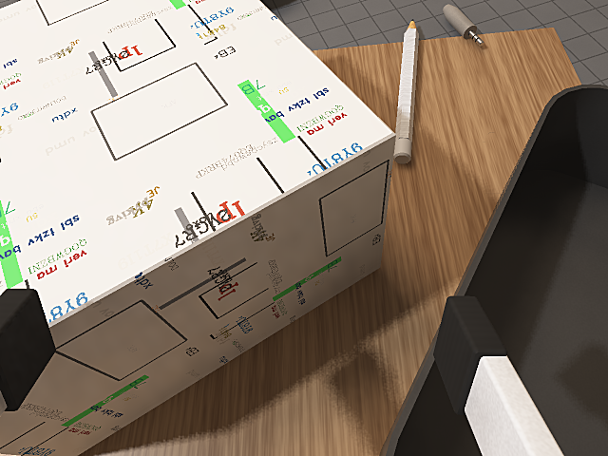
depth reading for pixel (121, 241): 5 inches
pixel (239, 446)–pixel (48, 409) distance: 3 inches
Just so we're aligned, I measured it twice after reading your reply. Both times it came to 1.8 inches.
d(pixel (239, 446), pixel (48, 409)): 1.8 inches
